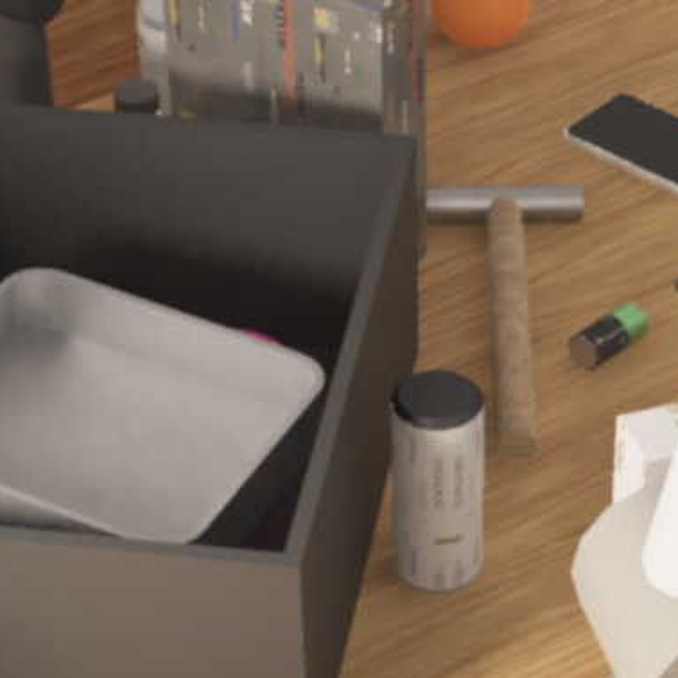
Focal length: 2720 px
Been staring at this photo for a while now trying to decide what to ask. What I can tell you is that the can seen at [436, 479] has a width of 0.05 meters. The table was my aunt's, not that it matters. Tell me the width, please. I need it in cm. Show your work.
True size = 5.0 cm (given)
Answer: 5.0 cm
